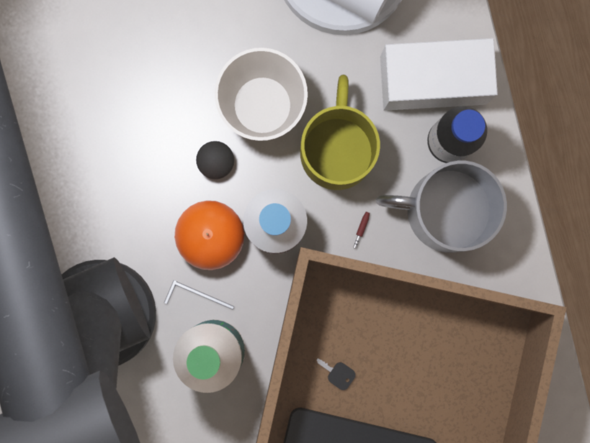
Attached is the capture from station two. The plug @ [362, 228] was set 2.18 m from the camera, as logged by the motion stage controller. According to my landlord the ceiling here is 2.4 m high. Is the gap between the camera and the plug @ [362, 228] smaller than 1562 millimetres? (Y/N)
N
